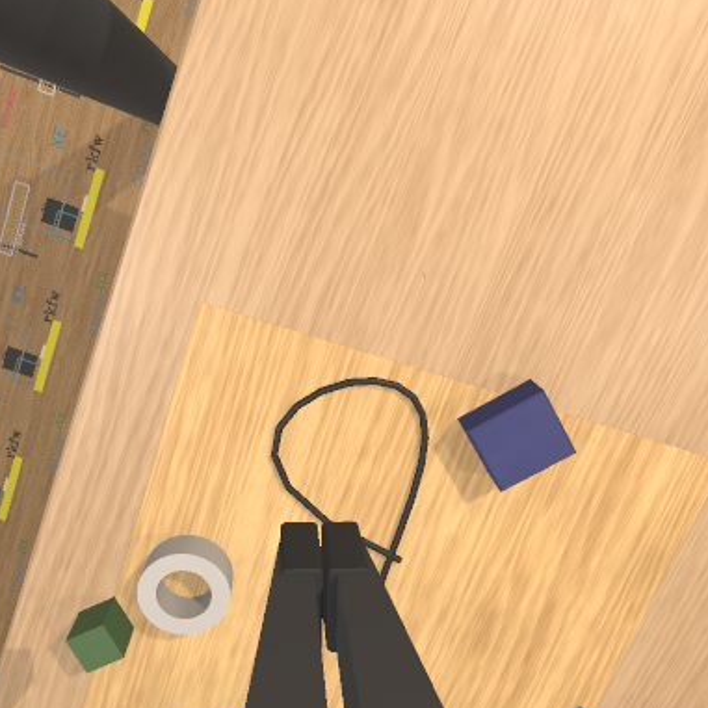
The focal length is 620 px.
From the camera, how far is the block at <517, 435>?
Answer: about 13.5 in
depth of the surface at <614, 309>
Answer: about 13.9 in
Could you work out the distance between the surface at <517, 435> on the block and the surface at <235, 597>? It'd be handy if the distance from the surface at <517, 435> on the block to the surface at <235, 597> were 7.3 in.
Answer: about 7.6 in
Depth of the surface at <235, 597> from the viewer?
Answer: about 14.9 in
